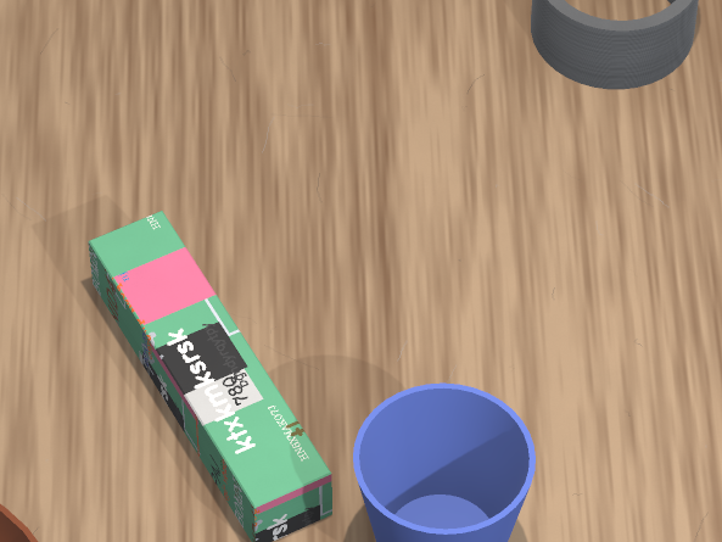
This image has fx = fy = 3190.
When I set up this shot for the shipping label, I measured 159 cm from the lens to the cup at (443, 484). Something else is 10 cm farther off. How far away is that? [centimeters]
169
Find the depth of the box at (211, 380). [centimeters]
160
